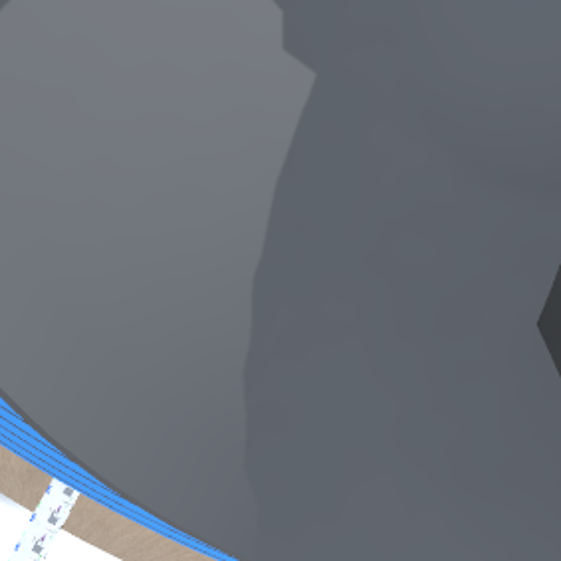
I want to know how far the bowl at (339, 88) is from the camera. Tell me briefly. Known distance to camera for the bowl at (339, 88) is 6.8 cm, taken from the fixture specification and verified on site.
That's 6.8 cm.
